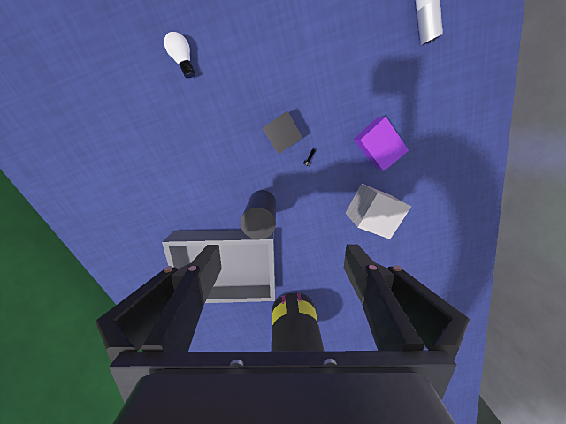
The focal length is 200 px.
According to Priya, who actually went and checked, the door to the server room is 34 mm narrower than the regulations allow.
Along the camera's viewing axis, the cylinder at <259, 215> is 206 mm out.
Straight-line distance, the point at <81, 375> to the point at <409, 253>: 655 mm.
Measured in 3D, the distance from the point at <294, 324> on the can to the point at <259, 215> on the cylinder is 172 mm.
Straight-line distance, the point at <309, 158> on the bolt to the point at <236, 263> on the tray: 191 mm.
